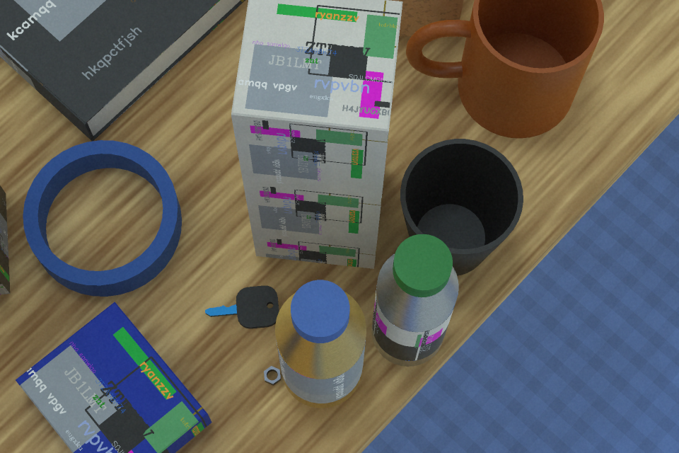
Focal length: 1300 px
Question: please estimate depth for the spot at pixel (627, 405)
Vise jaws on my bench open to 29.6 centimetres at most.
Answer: 149.8 centimetres

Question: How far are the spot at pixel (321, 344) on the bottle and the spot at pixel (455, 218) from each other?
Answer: 17.8 centimetres

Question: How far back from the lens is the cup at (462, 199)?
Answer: 80.8 centimetres

